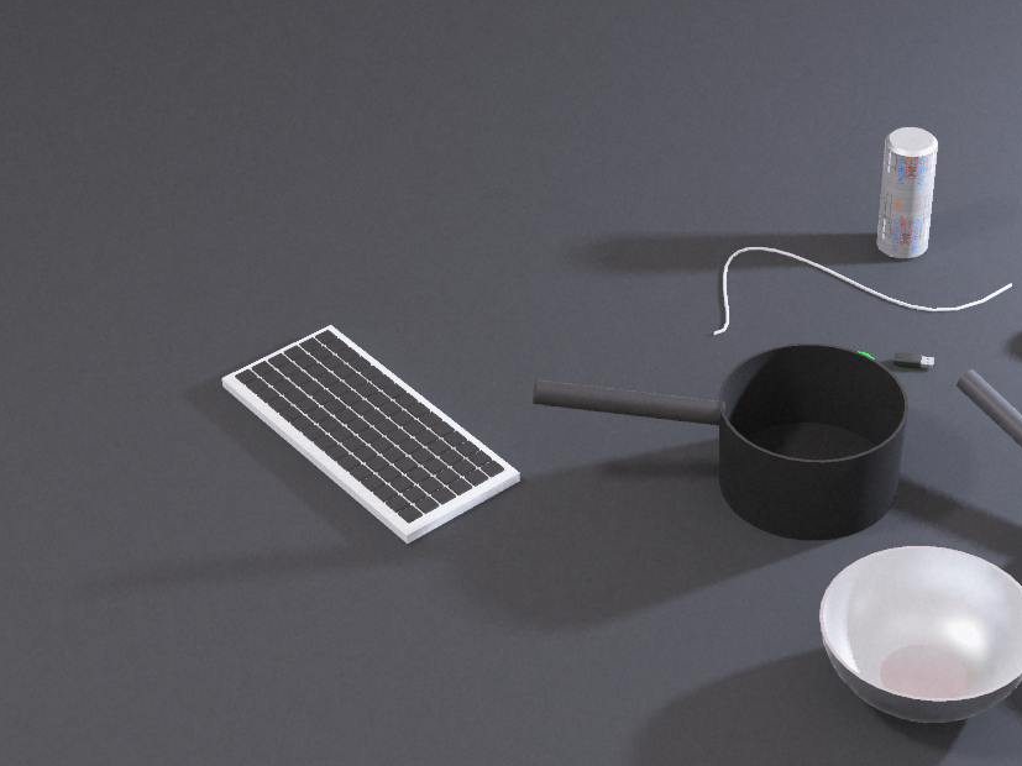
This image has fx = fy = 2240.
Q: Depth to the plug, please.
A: 220 cm
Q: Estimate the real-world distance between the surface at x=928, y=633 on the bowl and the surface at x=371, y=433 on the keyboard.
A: 56 cm
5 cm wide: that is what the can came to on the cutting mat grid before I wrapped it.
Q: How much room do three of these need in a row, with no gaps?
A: 15 cm
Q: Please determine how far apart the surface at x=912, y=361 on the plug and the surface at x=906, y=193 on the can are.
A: 19 cm
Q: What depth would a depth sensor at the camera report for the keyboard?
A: 205 cm
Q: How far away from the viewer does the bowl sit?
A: 186 cm
